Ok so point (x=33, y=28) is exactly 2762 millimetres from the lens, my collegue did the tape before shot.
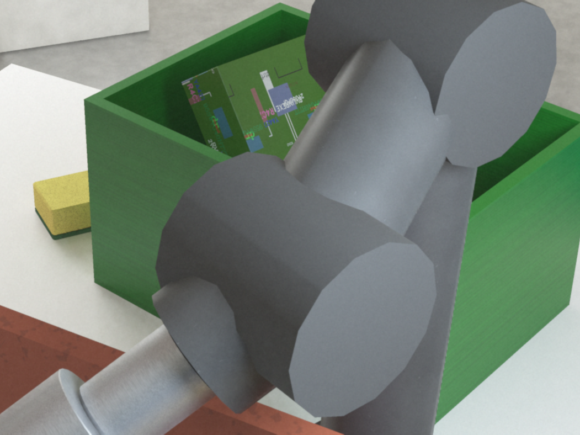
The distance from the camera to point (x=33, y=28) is 2762 millimetres.
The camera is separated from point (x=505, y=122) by 738 millimetres.
